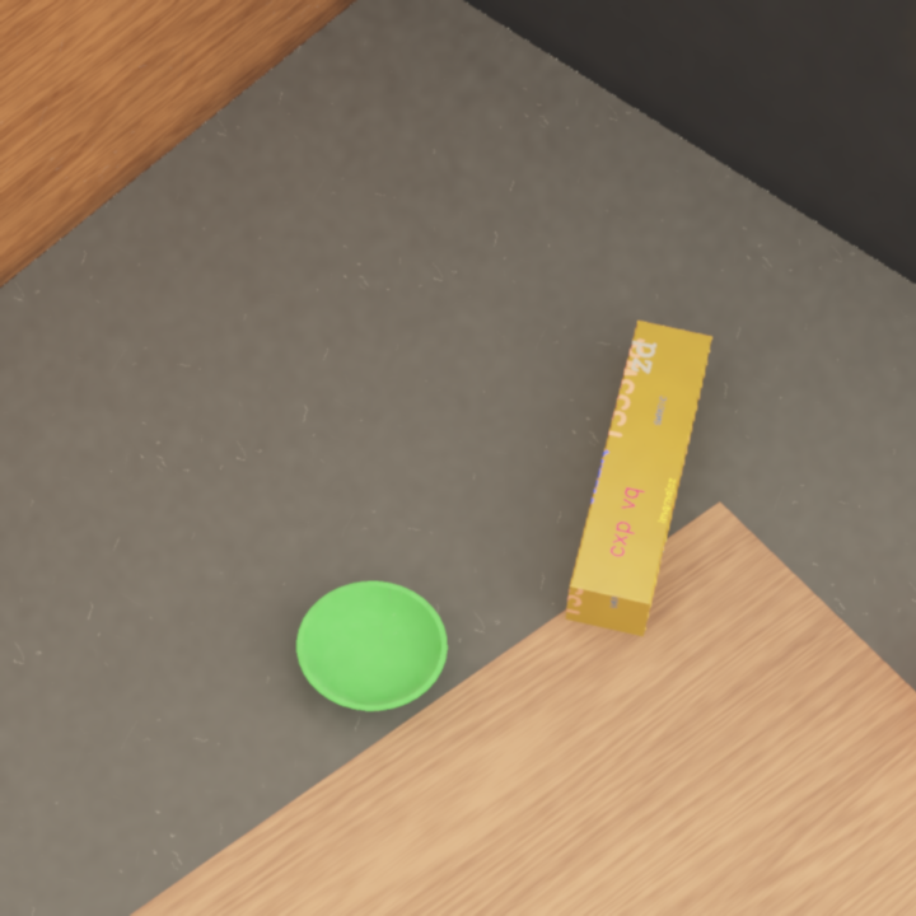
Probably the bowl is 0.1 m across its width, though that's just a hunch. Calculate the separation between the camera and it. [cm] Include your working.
Actual span ≈ 8.0 cm
Endpoints: (298, 645), (445, 645)
Apparent span = 445 - 298 = 147 px
Focal length ≈ 2520 px
Depth = focal length · actual span / apparent span = 2520 · 8.0 / 147 = 137.1 cm
